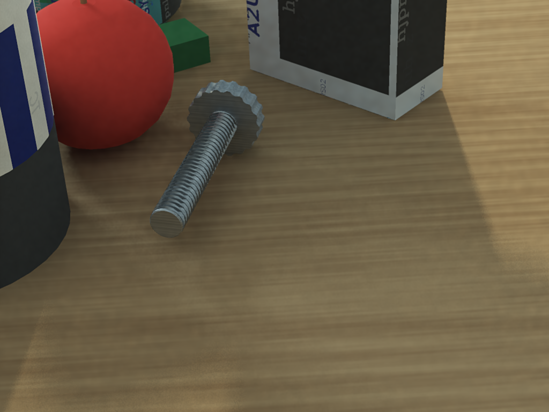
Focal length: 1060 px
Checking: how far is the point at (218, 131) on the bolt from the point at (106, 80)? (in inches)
about 1.8 inches

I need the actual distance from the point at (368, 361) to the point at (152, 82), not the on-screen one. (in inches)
about 5.7 inches

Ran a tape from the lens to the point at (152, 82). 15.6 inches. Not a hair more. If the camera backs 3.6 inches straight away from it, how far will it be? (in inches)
19.2 inches

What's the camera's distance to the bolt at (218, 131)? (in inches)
about 15.4 inches

